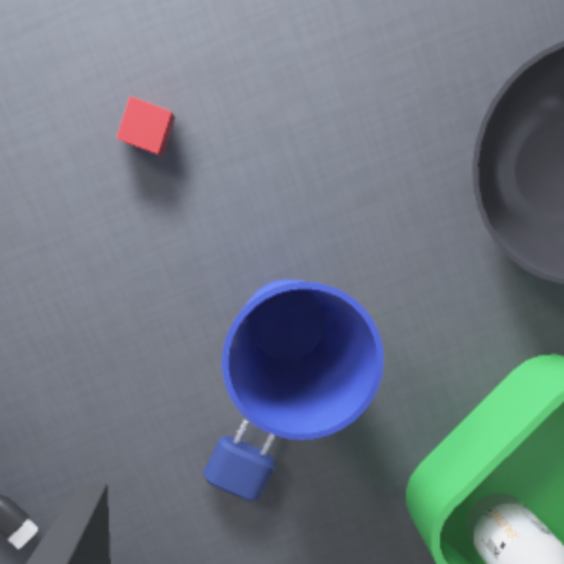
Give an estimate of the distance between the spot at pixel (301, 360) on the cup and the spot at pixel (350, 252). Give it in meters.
0.074 m.
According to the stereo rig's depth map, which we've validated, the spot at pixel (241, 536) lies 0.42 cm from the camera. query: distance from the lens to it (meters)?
Roughly 0.421 m. The 0.42 cm figure must have the wrong number or unit.
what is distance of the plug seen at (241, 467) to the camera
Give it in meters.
0.393 m.
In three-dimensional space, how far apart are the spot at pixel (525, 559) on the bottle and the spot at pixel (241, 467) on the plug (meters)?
0.173 m.
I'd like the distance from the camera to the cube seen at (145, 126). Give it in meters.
0.361 m.
